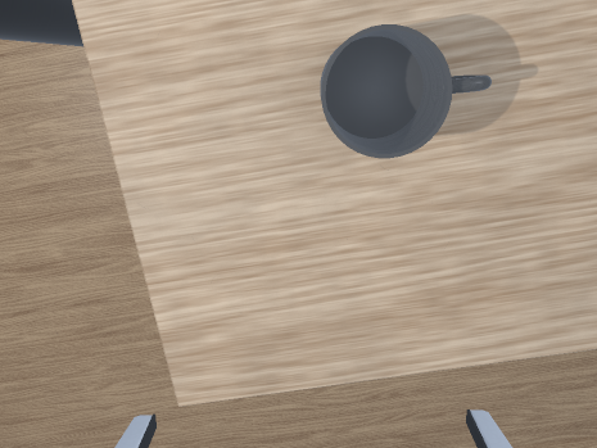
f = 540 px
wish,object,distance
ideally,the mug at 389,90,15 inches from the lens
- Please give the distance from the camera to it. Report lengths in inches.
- About 17.2 inches
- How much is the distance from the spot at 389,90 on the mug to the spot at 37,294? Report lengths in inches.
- About 44.5 inches
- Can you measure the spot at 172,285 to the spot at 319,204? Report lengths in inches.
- About 6.1 inches
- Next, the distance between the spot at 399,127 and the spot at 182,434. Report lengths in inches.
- About 46.8 inches
